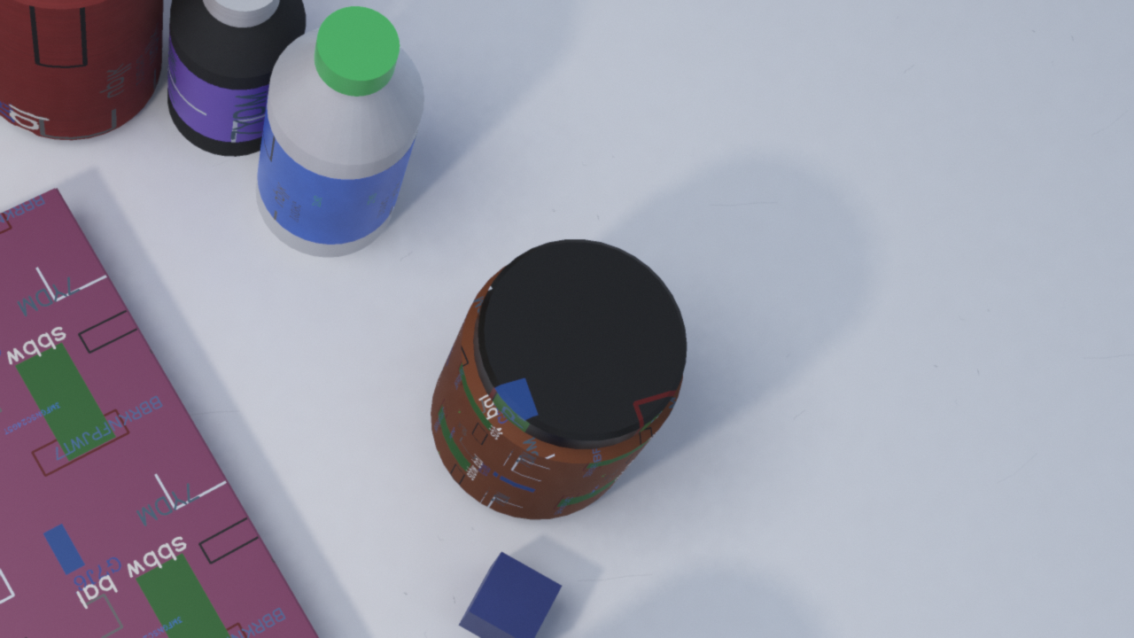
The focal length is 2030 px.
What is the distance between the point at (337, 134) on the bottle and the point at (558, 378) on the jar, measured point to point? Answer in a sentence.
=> They're about 12 cm apart.
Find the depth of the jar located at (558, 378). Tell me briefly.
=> About 73 cm.
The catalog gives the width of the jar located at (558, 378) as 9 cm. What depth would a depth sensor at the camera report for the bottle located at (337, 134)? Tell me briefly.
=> Depth: 83 cm.
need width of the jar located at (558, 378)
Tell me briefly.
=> 9 cm
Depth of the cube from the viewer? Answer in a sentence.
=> The camera is 87 cm from the cube.
